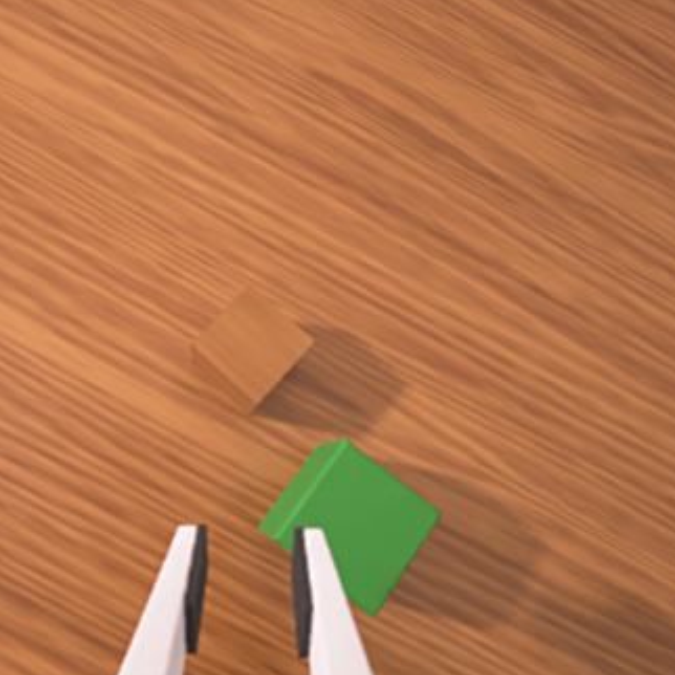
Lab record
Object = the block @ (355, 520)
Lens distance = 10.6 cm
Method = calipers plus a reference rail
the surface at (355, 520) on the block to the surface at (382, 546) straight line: 0.8 cm
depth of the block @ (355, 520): 10.6 cm
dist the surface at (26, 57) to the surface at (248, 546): 15.2 cm
